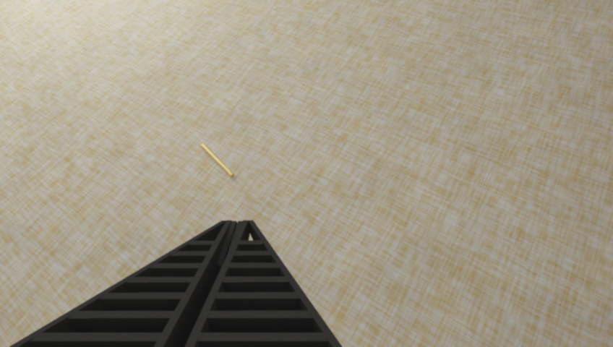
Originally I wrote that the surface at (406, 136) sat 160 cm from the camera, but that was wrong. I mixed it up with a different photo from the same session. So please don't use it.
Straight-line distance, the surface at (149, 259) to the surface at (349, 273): 21 cm.
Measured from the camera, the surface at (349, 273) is 30.8 cm away.
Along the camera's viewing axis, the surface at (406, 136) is 37.6 cm out.
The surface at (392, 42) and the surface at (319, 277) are 33.9 cm apart.
